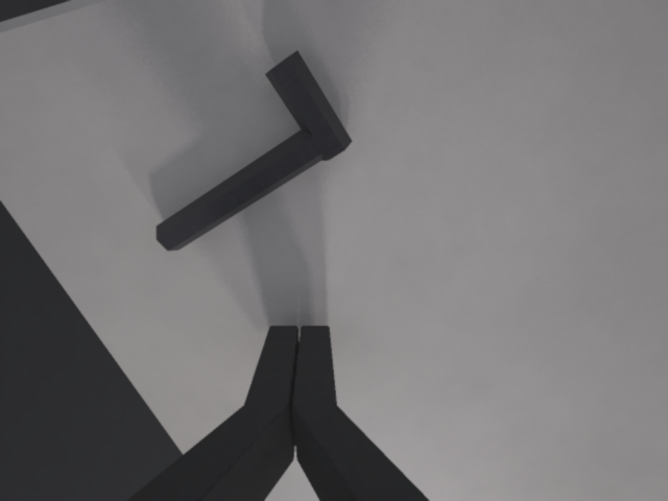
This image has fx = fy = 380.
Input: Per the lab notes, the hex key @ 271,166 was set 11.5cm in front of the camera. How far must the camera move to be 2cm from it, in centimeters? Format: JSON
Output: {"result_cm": 9.5}
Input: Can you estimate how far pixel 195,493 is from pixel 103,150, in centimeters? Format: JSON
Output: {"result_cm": 10.4}
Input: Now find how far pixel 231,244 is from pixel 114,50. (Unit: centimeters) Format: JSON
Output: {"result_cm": 6.8}
